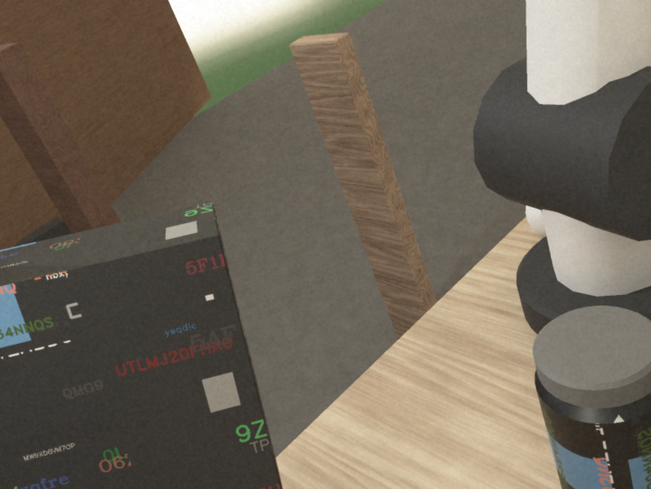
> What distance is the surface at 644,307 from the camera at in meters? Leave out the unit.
0.475
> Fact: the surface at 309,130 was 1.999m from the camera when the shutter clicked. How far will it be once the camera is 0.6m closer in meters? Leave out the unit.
1.399
